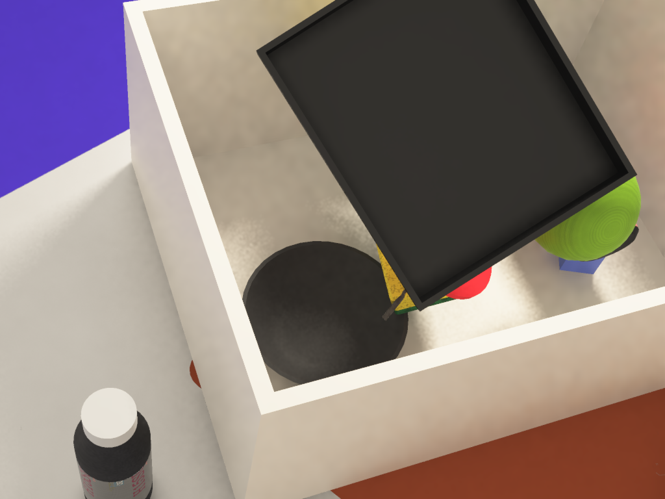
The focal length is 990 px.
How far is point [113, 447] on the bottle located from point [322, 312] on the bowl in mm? 221mm.
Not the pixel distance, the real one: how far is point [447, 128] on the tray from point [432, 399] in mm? 166mm.
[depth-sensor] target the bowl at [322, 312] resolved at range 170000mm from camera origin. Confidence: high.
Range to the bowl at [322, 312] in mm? About 728mm, going by the photo. Is 170000mm a typo?
